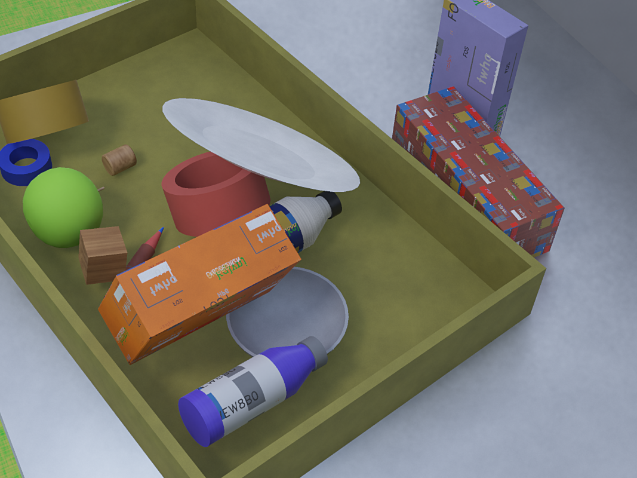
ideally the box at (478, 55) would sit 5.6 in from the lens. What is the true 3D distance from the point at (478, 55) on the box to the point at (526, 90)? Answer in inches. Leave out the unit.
7.3
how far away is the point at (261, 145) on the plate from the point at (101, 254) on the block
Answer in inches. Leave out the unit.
8.2
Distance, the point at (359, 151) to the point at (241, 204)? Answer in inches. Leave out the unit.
7.5
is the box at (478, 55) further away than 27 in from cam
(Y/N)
Y
